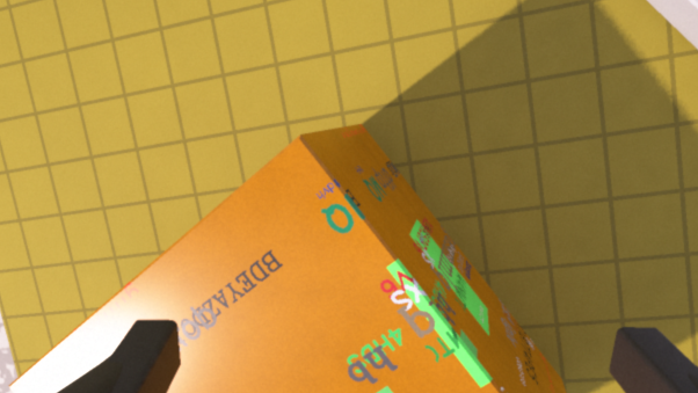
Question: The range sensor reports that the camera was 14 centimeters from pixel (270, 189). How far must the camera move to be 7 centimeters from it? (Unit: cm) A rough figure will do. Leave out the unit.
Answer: 7

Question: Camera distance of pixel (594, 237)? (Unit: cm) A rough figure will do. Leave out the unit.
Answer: 20

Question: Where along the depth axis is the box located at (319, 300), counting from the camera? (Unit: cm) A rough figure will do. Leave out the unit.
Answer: 14

